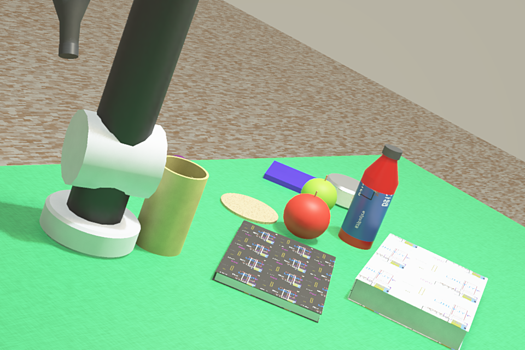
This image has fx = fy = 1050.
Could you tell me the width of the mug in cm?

7 cm

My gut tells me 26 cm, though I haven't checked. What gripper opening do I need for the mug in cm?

7 cm

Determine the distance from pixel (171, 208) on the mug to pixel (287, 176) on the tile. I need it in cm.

51 cm

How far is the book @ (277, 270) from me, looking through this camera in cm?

142 cm

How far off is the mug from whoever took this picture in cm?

134 cm

